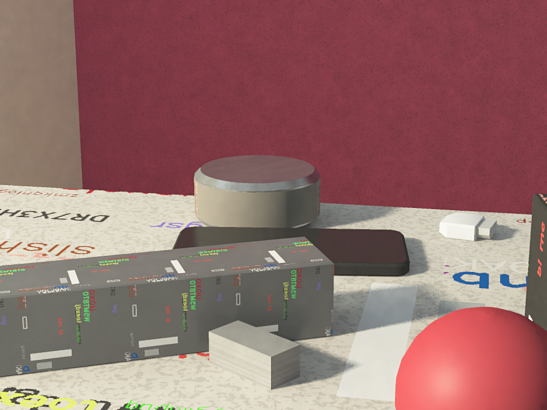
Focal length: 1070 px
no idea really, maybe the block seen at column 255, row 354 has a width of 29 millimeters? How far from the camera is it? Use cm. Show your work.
True span ≈ 2.4 cm
Edges: (244, 378), (263, 330)
Span in the image = √((263 - 244)² + (378 - 330)²) = 52 px
Distance = focal length × true span / span in the image = 1070 × 2.4 / 52 = 49.4 cm
